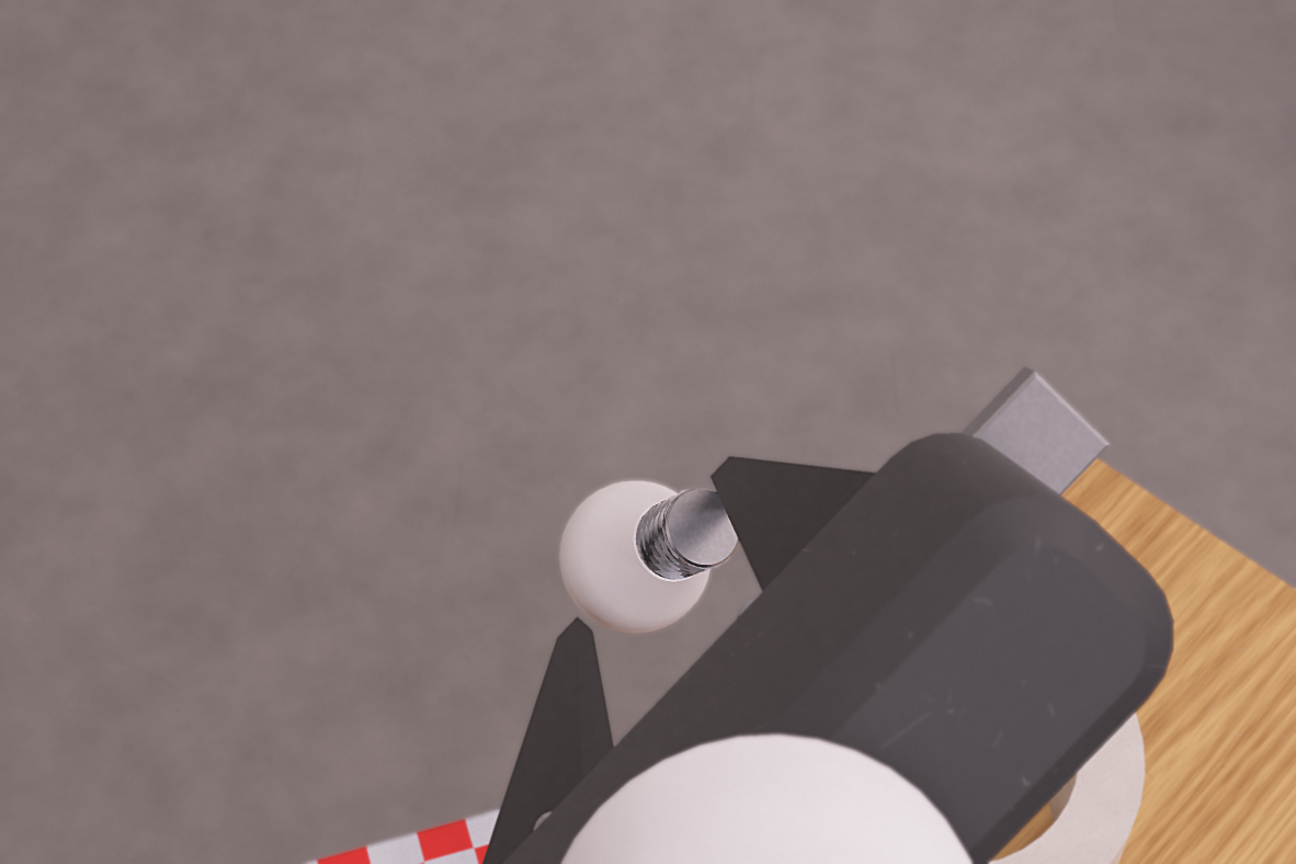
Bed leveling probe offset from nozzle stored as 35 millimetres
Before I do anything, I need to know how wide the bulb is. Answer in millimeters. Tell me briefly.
It measures about 26 millimetres.
